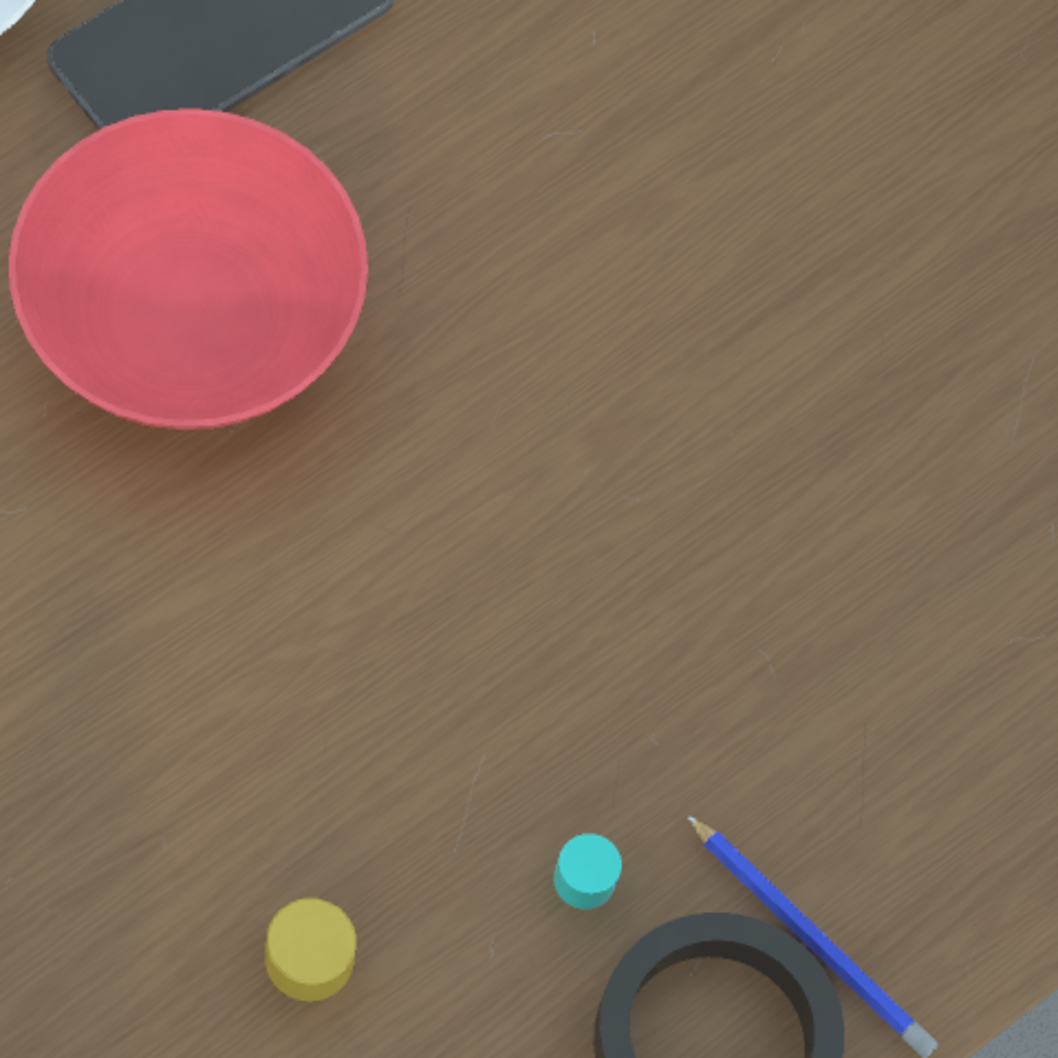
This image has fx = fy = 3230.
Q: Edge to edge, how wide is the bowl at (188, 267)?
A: For the bowl at (188, 267), the width is 15 cm.
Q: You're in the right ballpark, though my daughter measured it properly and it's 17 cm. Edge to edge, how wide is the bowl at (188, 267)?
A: For the bowl at (188, 267), the width is 17 cm.
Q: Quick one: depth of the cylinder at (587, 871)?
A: The camera sees the cylinder at (587, 871) at a depth of 150 cm.
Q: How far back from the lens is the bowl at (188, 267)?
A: The distance from the camera to the bowl at (188, 267) is 163 cm.
